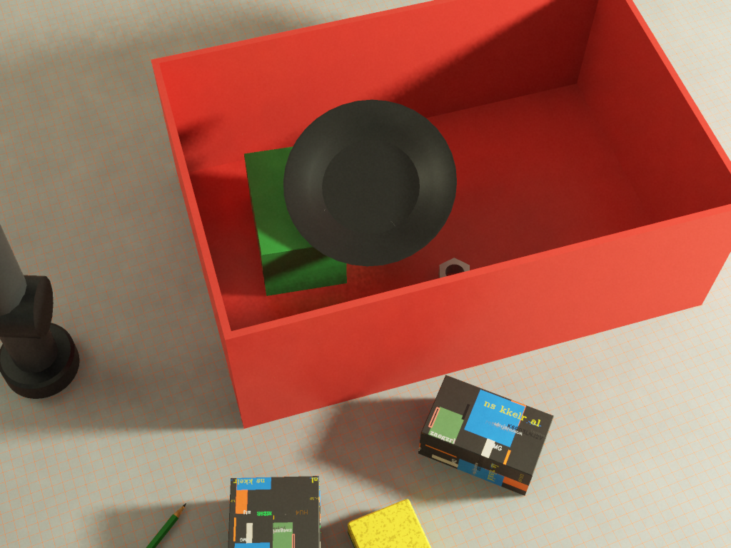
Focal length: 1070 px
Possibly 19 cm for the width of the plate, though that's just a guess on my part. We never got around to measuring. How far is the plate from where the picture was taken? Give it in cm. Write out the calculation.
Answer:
Physical size ≈ 20.9 cm
Edge pixels: (283, 183), (456, 183)
Apparent size = 456 - 283 = 173 px
Depth = focal length · physical size / apparent size = 1070 · 20.9 / 173 = 129.3 cm
